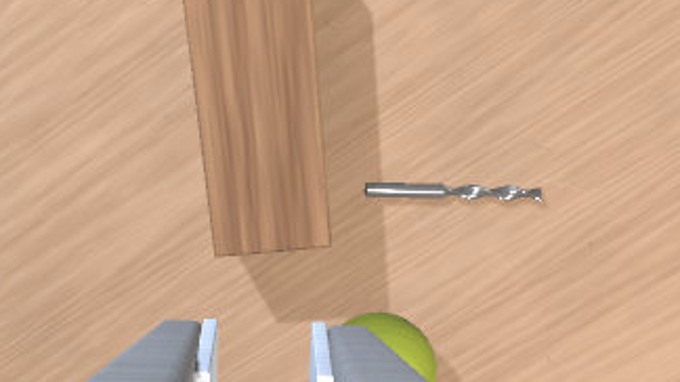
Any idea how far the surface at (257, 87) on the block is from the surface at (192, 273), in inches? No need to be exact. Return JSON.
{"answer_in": 5}
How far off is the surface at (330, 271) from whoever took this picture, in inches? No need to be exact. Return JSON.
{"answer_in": 18}
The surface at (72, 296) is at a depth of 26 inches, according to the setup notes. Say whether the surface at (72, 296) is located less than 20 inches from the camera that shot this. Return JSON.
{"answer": false}
